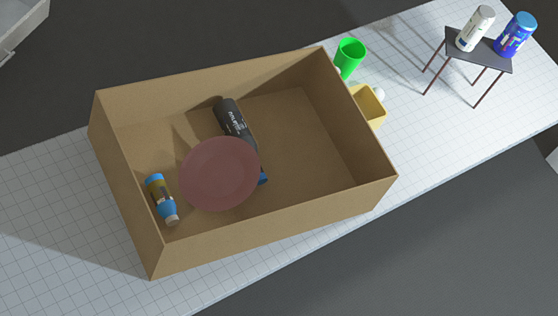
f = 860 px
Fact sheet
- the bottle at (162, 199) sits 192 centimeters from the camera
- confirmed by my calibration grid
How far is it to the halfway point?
Going by the figure you gave, it's 96 centimeters.
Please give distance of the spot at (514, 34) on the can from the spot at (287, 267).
From the spot at (514, 34) on the can to the spot at (287, 267) it is 99 centimeters.
